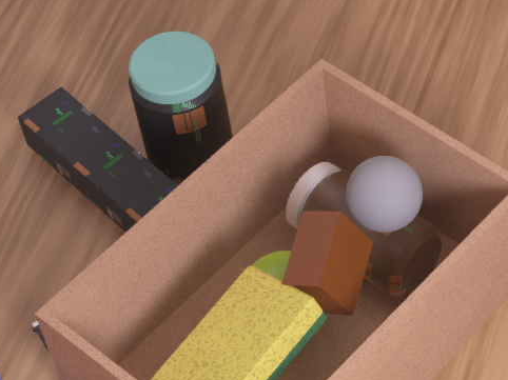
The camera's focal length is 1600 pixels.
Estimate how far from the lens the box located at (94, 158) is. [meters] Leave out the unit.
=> 1.292
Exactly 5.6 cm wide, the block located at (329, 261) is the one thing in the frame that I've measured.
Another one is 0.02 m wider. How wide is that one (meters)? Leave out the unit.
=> 0.076
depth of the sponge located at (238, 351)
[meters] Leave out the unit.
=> 1.099
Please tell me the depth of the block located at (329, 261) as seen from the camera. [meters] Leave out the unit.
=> 1.116
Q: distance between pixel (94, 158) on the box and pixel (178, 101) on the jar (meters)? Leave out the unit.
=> 0.097
